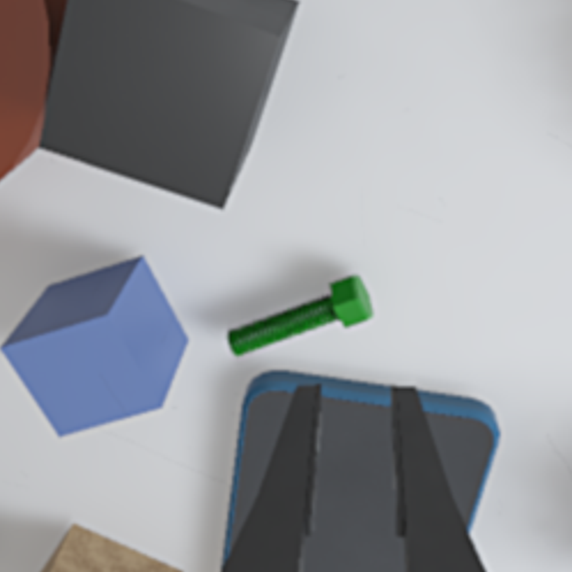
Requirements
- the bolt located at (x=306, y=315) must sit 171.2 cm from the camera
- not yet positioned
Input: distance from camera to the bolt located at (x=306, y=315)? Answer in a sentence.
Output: The distance between the lens and the bolt located at (x=306, y=315) is 19.9 cm.
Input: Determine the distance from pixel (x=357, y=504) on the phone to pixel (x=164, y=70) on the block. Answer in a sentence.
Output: The Euclidean distance from pixel (x=357, y=504) on the phone to pixel (x=164, y=70) on the block measures 14.7 cm.
